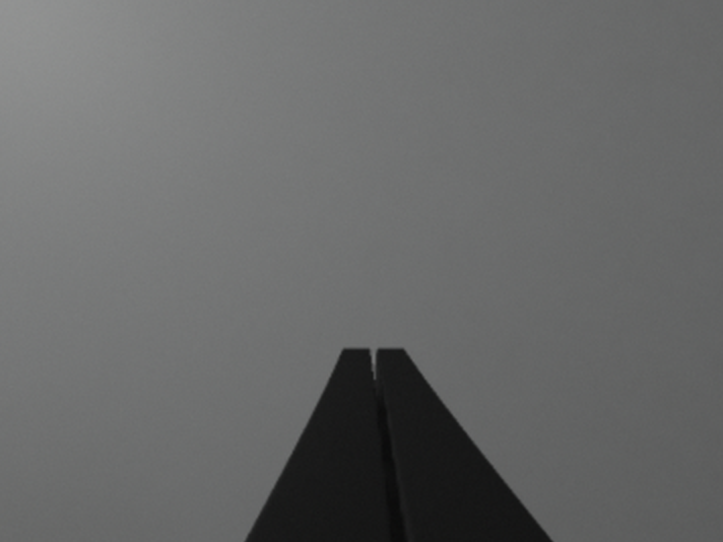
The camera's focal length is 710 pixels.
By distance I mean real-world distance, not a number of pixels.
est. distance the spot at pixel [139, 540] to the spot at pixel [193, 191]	12 cm
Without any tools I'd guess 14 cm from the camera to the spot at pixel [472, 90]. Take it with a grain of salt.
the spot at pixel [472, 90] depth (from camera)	23 cm
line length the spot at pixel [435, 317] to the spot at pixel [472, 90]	8 cm
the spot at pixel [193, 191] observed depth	24 cm
